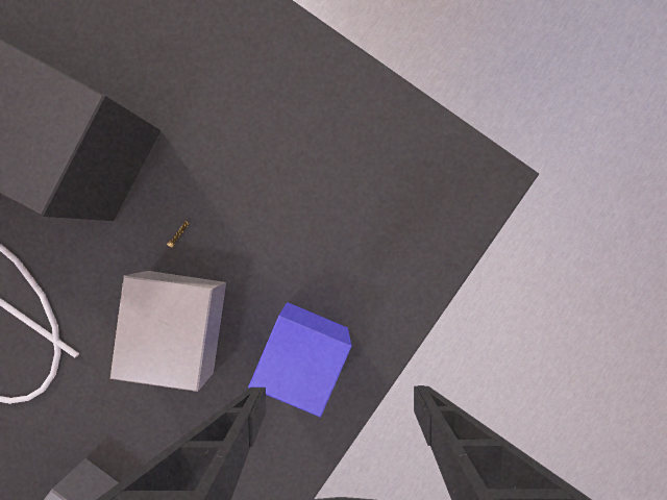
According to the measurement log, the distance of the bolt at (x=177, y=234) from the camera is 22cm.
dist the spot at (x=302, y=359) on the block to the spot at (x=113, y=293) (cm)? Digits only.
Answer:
12
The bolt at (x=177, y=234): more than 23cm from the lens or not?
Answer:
No.
